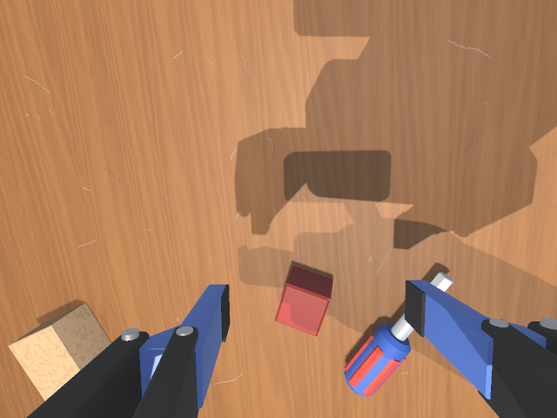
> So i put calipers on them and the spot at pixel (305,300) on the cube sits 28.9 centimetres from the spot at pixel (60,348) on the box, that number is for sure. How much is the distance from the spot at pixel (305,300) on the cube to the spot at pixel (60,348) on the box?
28.9 centimetres
